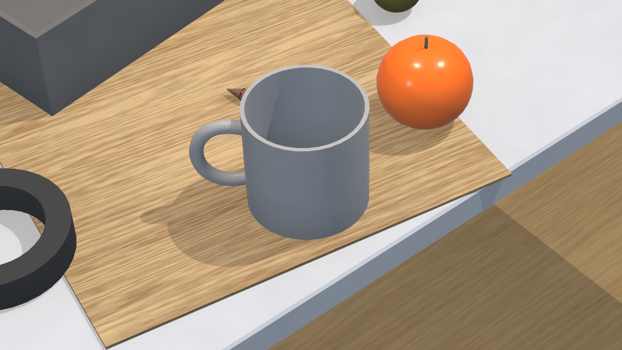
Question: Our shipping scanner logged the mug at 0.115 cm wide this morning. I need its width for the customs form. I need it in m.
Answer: 0.115 cm can't be right. It looks like about 0.115 m.

